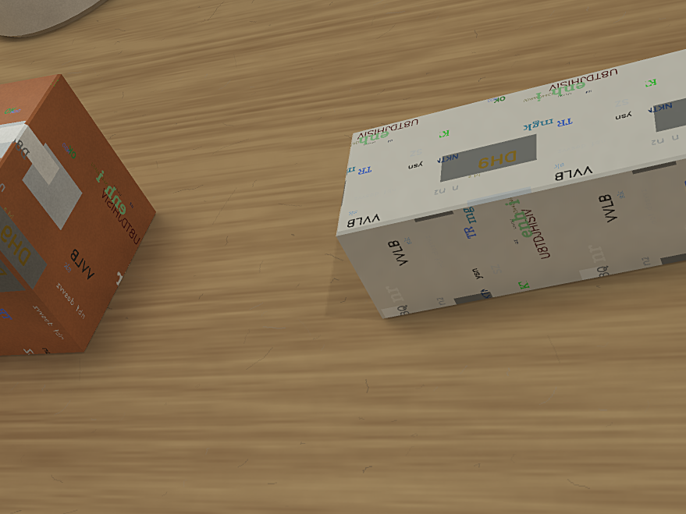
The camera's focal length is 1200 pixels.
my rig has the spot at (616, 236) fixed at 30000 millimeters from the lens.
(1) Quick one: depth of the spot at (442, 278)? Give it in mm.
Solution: around 353 millimeters
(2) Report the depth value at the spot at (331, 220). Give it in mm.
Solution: around 413 millimeters
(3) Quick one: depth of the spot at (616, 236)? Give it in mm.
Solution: I think there's been a mix-up: it looks like 333 millimeters, not 30000 millimeters.
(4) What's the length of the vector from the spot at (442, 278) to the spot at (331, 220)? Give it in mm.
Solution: around 71 millimeters
